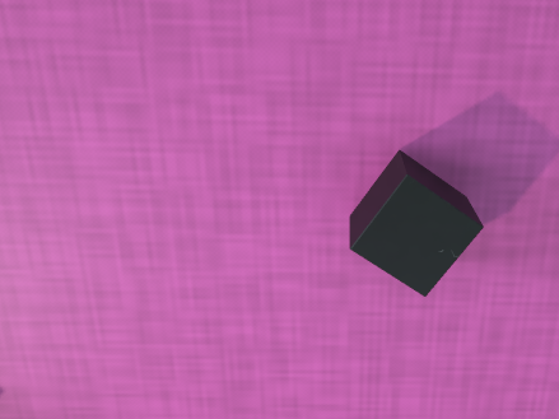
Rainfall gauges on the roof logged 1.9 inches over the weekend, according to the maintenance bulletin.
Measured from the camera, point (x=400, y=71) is 9 inches away.
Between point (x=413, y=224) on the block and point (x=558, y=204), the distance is 3 inches.
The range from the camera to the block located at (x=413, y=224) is 9 inches.
